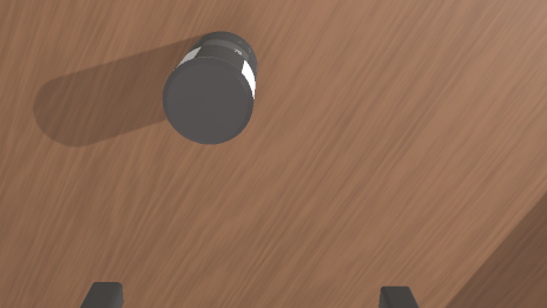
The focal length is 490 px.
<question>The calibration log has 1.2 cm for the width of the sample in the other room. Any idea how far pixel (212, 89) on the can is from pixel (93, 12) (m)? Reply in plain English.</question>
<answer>Around 0.176 meters, point to point.</answer>
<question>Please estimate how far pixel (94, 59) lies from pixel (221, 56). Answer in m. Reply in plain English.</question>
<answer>That's roughly 0.171 meters.</answer>
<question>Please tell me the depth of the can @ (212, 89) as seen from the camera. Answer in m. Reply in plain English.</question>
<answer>The depth is 0.346 meters.</answer>
